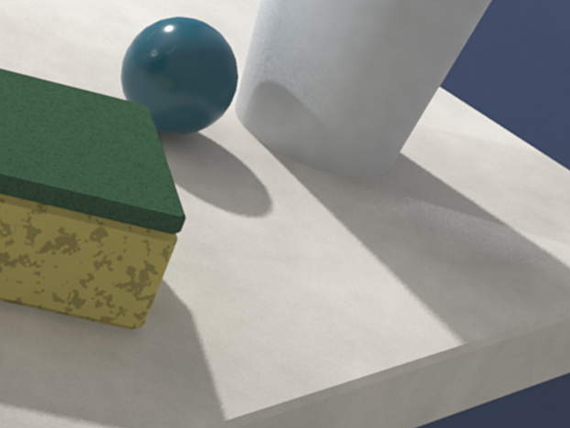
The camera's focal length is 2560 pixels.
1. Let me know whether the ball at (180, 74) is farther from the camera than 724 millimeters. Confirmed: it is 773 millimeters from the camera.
Yes
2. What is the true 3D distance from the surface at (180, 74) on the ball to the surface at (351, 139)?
Straight line: 66 millimeters.
